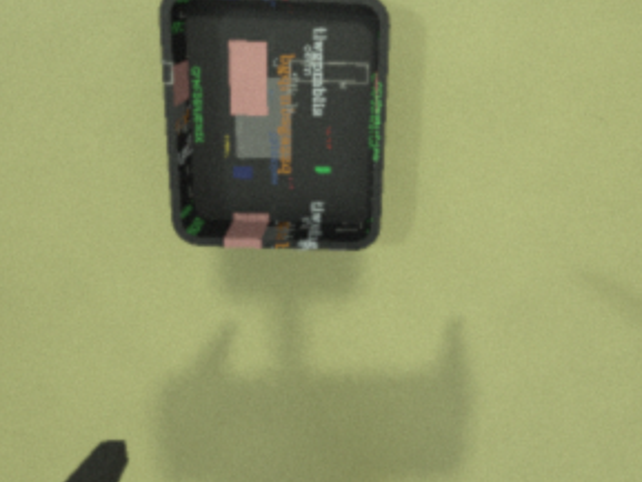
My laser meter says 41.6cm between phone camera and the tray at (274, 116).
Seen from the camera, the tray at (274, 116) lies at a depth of 41.6cm.
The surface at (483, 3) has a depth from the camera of 38.7cm.
